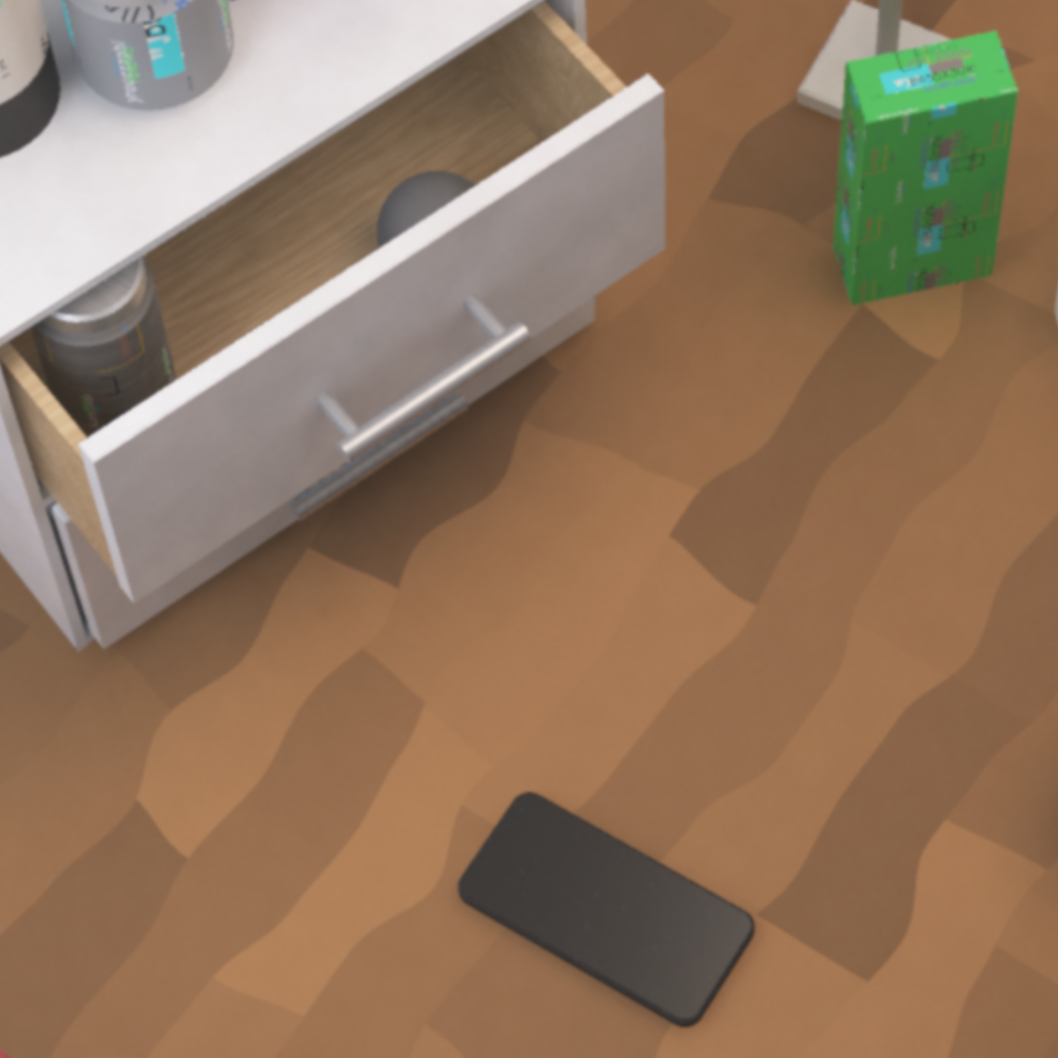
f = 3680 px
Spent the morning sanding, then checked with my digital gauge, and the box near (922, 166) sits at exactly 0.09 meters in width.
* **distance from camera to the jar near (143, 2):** 1.67 meters
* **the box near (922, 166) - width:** 0.09 meters
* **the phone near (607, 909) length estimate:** 0.14 meters
